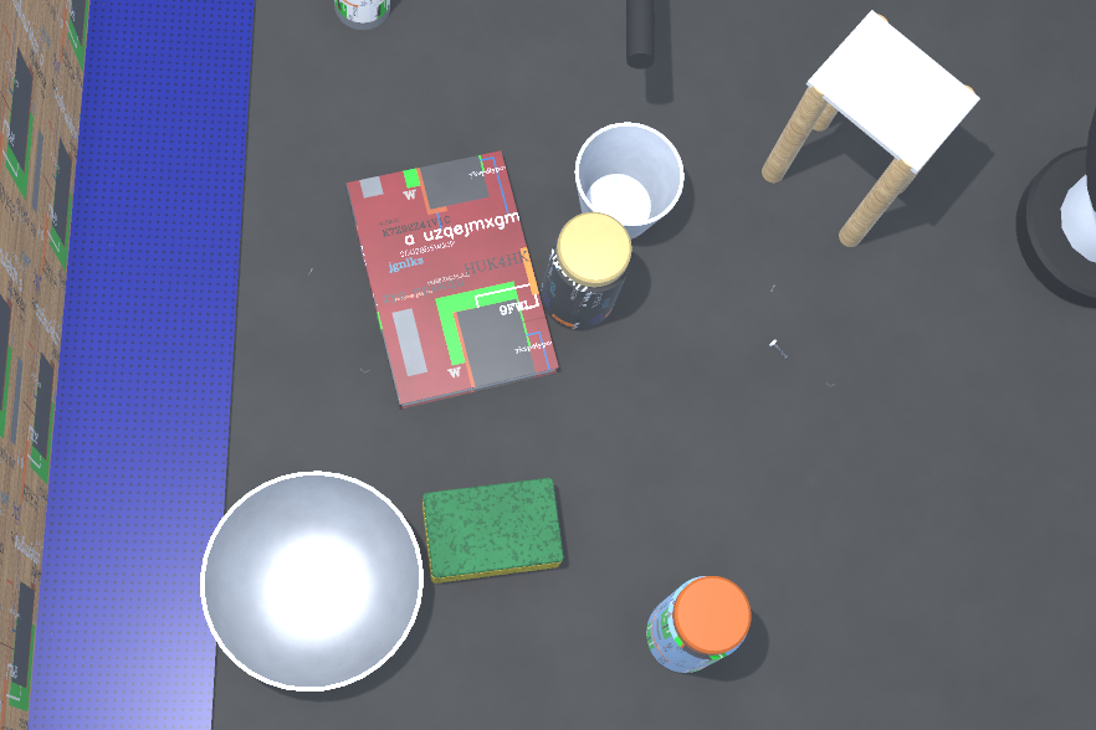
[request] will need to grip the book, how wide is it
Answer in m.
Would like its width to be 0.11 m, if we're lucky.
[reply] 0.13
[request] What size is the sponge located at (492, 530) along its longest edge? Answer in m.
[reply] 0.1
